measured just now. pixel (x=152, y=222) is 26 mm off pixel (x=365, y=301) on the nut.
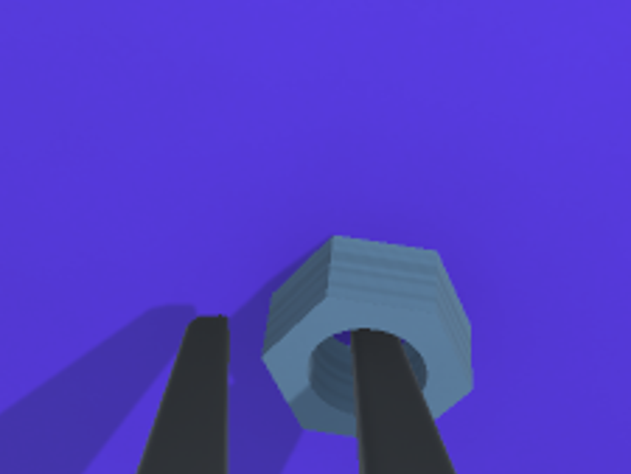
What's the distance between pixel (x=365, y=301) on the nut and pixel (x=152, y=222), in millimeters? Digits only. 26
